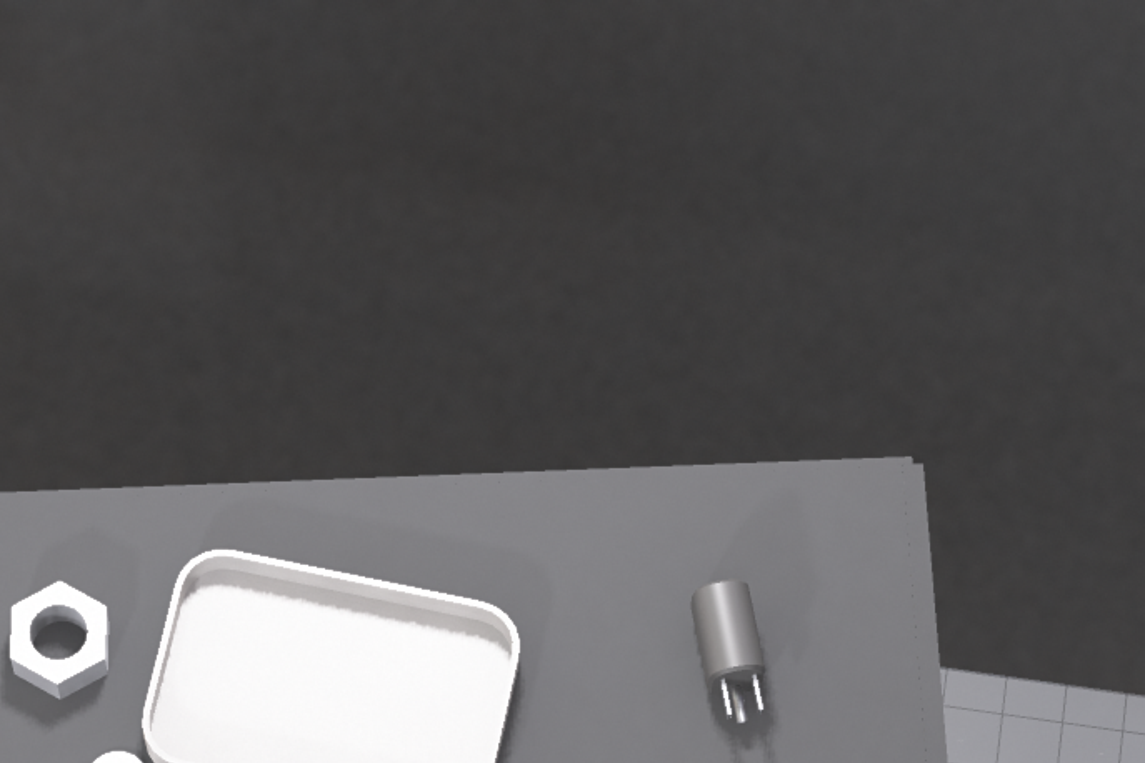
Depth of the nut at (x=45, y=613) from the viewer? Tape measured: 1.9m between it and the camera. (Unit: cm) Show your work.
Depth = 190.0 cm (from the question)
No estimate is needed, so the answer is 190.0 cm.
